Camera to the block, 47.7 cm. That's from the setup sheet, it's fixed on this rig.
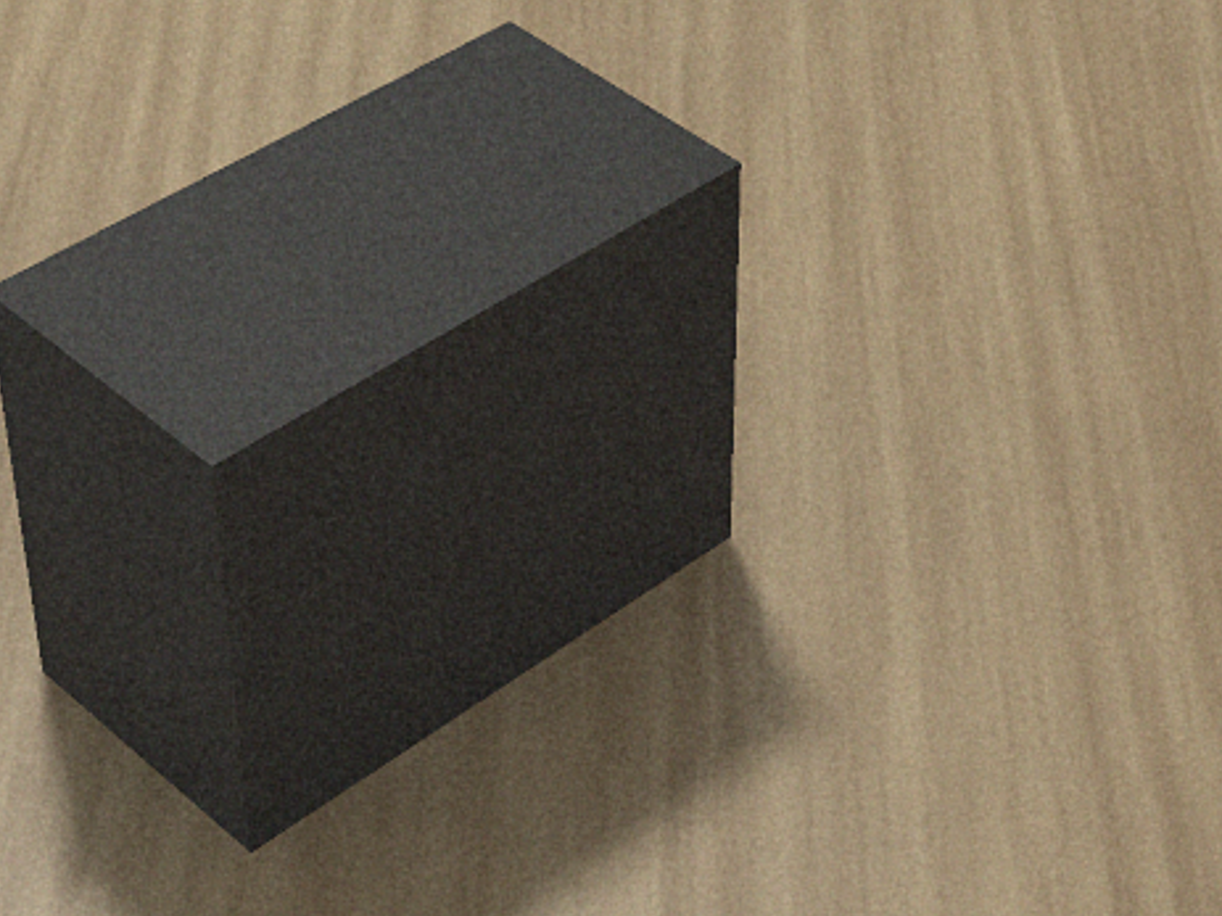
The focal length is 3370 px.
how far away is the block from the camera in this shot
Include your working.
Depth ≈ 47.7 cm (given)
No estimate is needed, so the answer is 47.7 cm.
